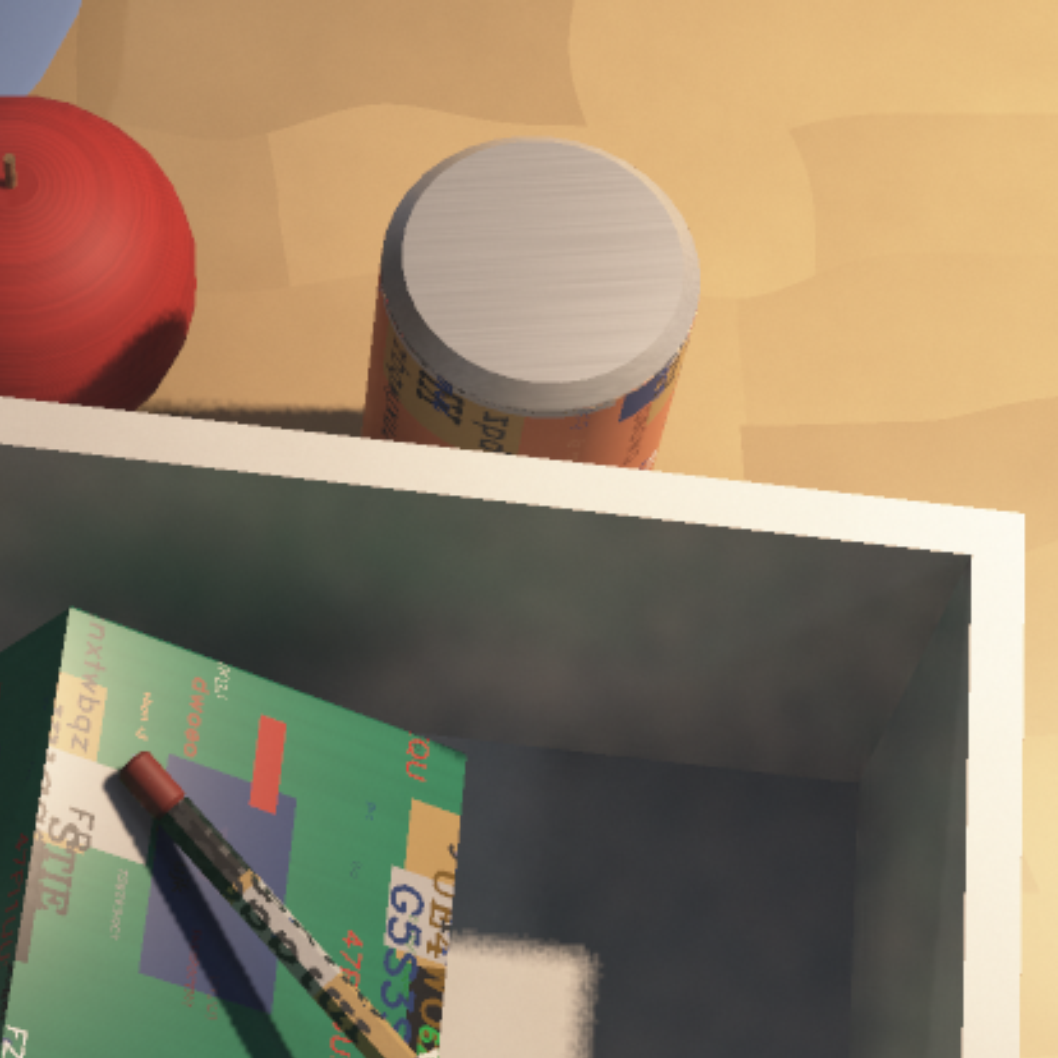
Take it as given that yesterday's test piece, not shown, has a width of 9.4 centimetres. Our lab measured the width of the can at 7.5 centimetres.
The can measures 7.5 centimetres across.
